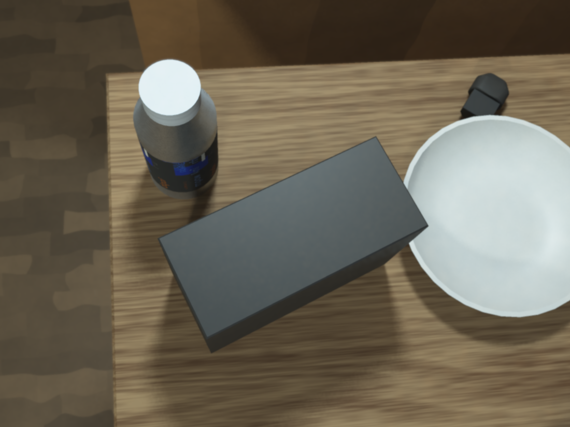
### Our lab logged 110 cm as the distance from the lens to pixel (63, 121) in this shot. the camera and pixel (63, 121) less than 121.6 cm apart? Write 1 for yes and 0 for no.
1

